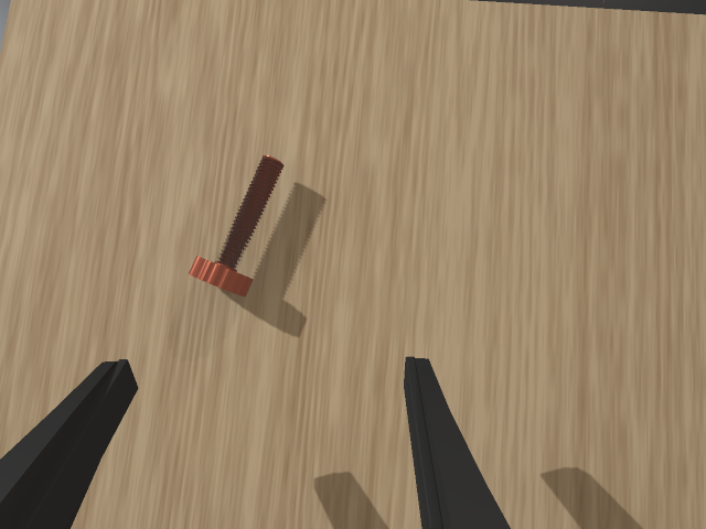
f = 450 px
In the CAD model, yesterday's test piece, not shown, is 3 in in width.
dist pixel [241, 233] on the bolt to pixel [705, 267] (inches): 6
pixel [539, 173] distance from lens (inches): 6
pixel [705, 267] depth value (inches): 6
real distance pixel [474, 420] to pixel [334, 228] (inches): 3
